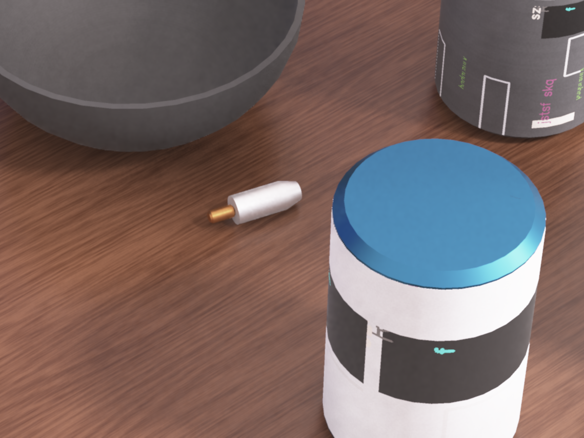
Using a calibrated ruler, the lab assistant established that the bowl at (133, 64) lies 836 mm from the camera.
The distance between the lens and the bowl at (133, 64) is 836 mm.
